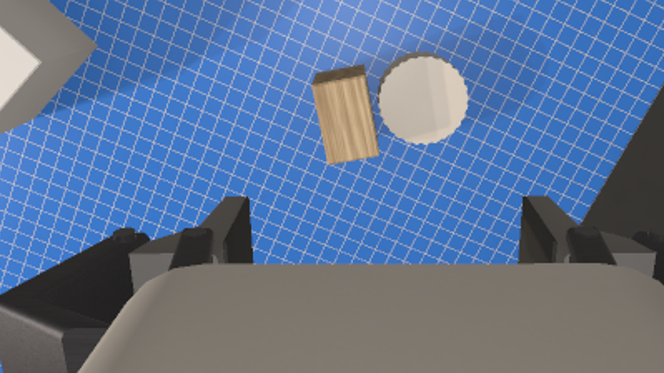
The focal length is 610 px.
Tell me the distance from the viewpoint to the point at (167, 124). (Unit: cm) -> 38.9
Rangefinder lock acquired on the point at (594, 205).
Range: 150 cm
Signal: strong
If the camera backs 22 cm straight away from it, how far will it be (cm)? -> 172
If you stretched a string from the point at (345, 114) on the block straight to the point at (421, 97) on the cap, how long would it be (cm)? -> 5.3
